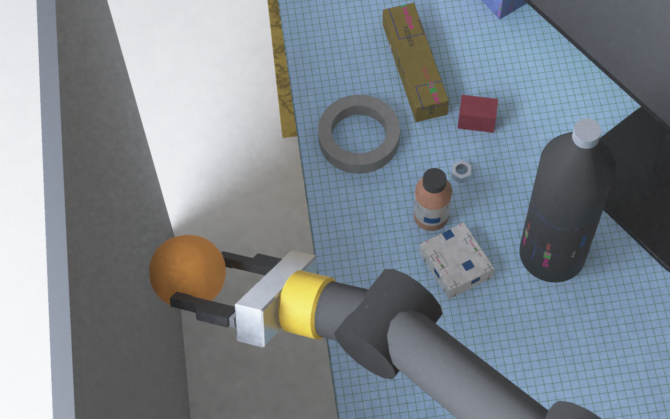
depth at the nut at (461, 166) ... 1.8 m.
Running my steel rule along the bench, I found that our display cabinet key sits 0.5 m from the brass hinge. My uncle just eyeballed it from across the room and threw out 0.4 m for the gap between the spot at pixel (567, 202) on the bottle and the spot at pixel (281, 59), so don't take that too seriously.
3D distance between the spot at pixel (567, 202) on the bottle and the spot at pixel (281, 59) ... 1 m.
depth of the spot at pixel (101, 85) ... 1.7 m.
